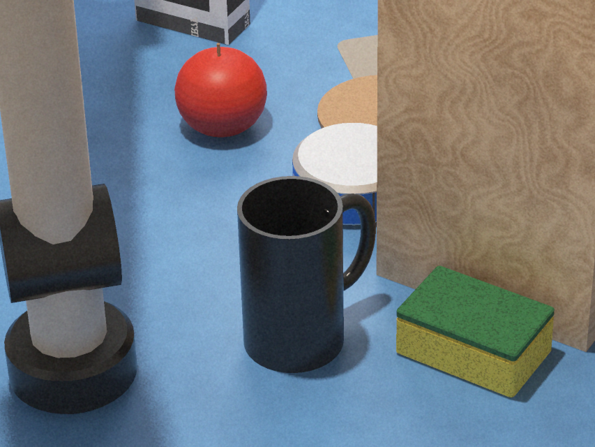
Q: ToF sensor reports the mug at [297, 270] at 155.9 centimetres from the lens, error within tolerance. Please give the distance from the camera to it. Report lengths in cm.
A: 155.9 centimetres
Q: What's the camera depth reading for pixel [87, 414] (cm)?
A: ~158.9 centimetres
